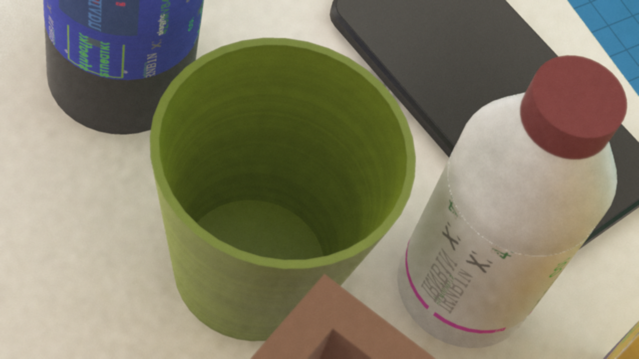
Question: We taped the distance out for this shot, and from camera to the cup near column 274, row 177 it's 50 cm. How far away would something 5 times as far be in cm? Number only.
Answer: 250

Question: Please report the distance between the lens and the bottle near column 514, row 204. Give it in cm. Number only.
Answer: 41.3

